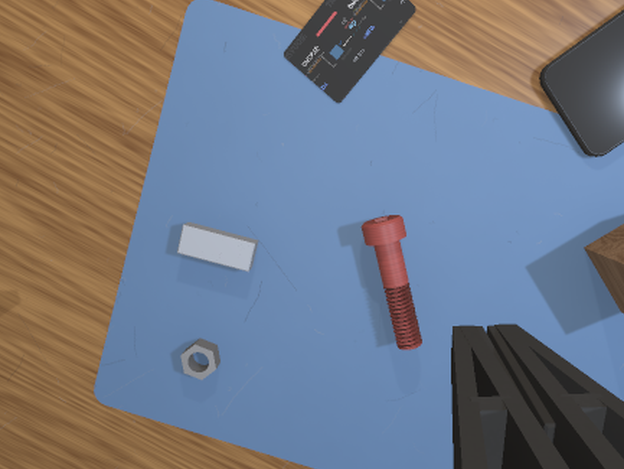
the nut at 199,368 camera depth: 38.8 cm.
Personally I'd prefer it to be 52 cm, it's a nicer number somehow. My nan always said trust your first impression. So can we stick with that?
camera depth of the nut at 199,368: 38.8 cm.
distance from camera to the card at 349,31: 34.2 cm.
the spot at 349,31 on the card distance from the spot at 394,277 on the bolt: 17.9 cm.
